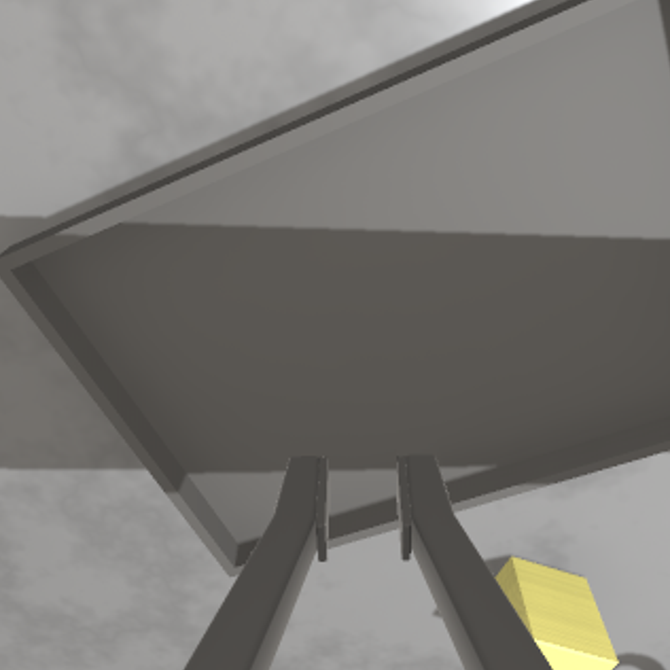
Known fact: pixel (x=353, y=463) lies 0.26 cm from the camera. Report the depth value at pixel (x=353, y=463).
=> Roughly 0.263 meters. The 0.26 cm figure must have the wrong number or unit.
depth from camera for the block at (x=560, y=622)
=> approx. 0.275 meters
